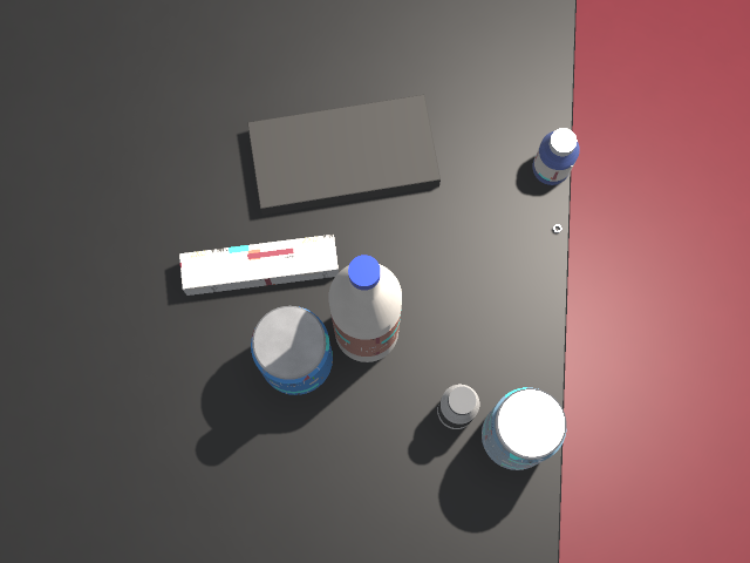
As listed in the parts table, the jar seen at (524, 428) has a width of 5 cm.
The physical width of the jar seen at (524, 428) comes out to 5 cm.
